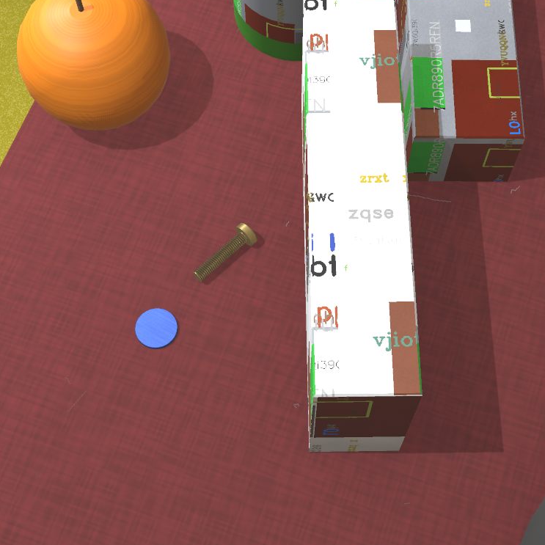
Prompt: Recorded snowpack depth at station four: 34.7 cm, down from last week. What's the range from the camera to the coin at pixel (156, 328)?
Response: In camera coordinates, the coin at pixel (156, 328) has a depth of 45.6 cm.

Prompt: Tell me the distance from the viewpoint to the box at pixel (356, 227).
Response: The box at pixel (356, 227) is at a depth of 38.4 cm.

